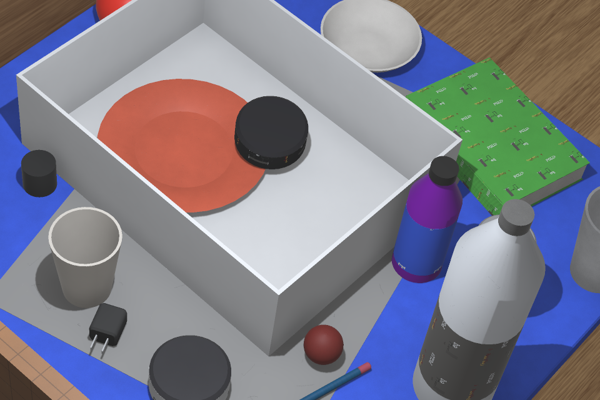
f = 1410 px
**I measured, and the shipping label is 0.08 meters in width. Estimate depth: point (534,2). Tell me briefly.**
The distance between the lens and point (534,2) is 3.2 meters.

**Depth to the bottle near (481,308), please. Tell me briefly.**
The bottle near (481,308) sits 1.3 meters from the camera.

